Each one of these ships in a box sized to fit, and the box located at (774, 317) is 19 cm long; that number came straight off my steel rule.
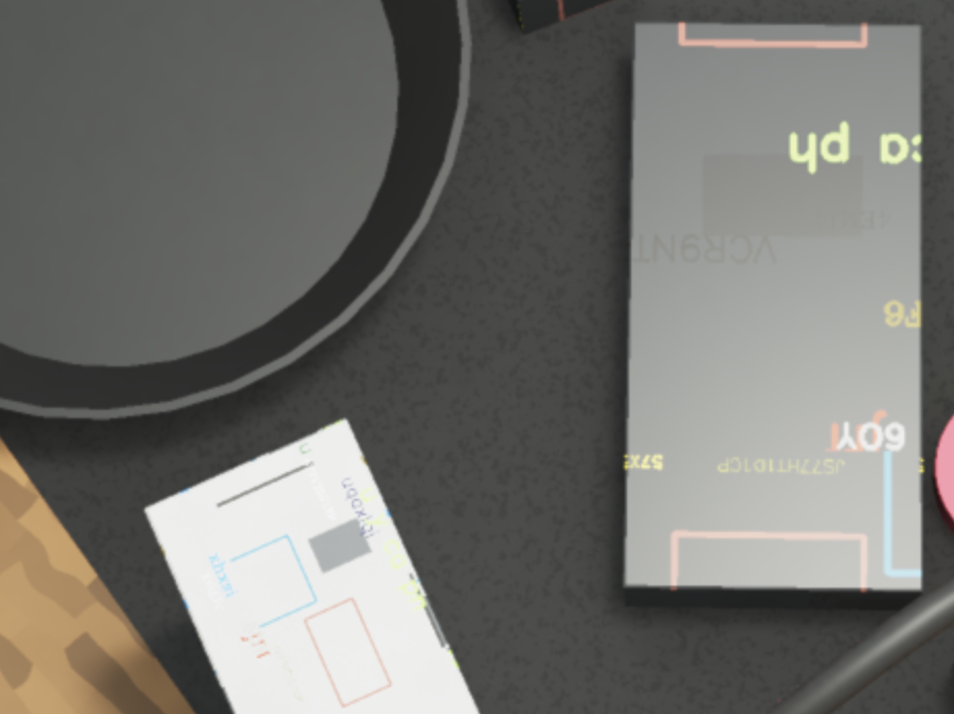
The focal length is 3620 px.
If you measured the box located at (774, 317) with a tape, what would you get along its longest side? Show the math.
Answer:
Physical size = 19.0 cm (your figure)
No estimate is needed, so the answer is 19.0 cm.
